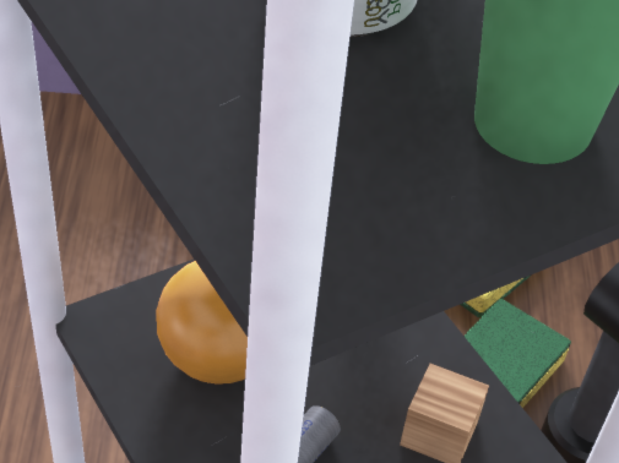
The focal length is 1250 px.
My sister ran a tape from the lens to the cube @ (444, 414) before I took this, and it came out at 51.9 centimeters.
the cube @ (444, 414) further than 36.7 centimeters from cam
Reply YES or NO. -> YES
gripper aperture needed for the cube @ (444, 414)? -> 2.8 centimeters
